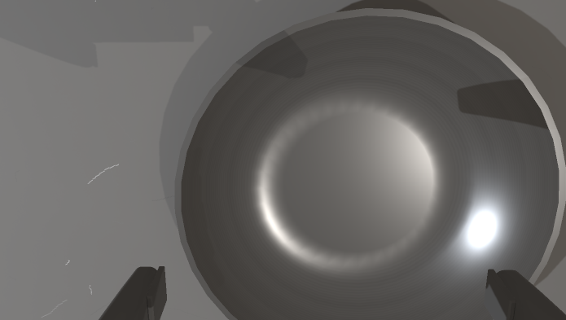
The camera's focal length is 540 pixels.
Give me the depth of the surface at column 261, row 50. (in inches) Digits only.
9
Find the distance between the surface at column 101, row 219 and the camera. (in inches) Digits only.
11.3
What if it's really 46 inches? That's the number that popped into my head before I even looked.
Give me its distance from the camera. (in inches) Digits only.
11.3
